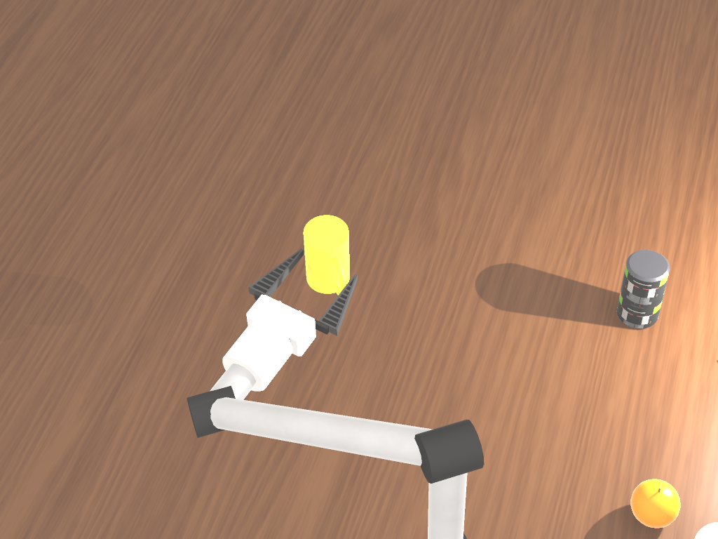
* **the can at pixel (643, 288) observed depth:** 6 ft
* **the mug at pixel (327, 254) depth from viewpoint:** 6 ft
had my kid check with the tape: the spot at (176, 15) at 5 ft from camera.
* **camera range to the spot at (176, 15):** 5 ft
